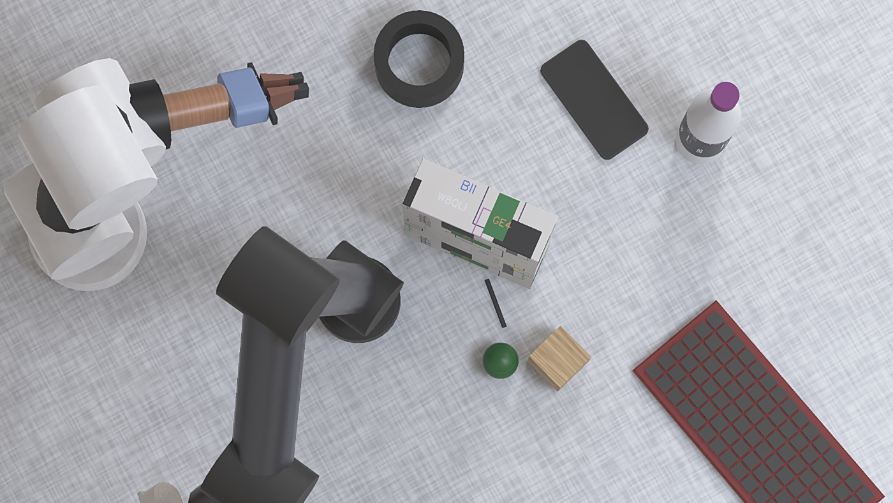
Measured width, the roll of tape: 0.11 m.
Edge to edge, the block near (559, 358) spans 0.06 m.
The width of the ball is 0.04 m.
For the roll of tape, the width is 0.11 m.
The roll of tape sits 2.6 m from the camera.
